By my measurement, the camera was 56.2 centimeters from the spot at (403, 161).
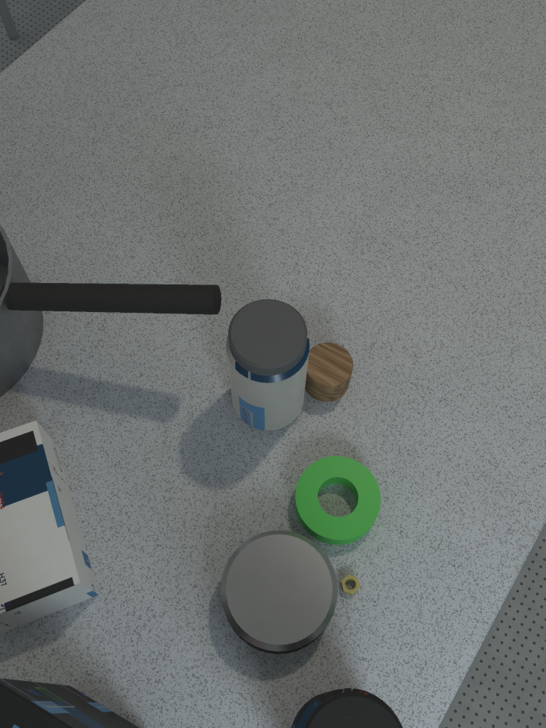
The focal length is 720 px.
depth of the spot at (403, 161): 56.2 centimeters
